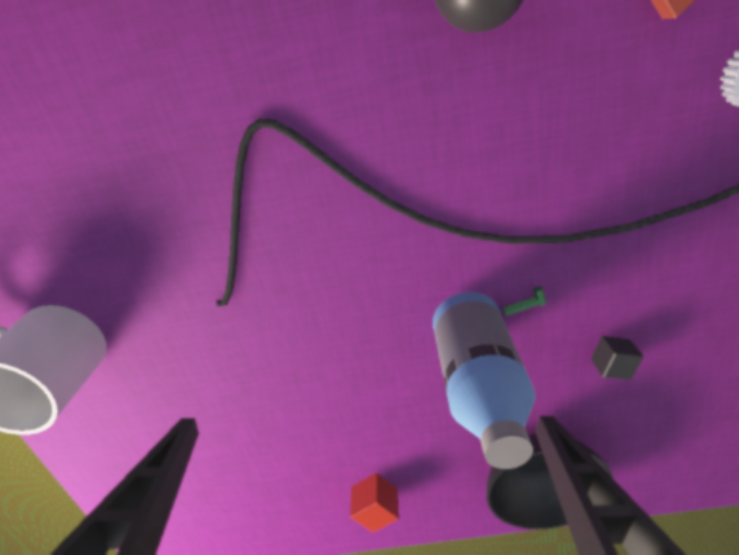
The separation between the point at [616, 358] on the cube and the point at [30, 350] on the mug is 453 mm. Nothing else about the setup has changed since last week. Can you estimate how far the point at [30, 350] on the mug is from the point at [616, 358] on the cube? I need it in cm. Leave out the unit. 45.3
